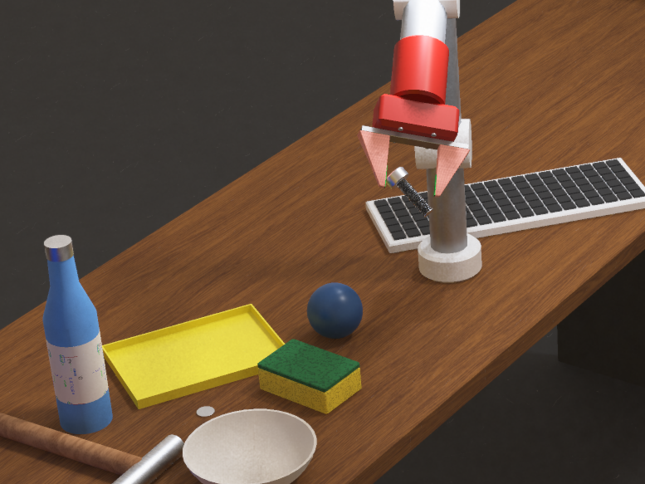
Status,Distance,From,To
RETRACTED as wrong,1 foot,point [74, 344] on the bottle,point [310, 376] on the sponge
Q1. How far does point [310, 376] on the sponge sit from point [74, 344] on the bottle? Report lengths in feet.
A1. 0.9 feet

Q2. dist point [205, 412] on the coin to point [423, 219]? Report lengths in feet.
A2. 1.6 feet

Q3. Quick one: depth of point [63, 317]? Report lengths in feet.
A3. 7.3 feet

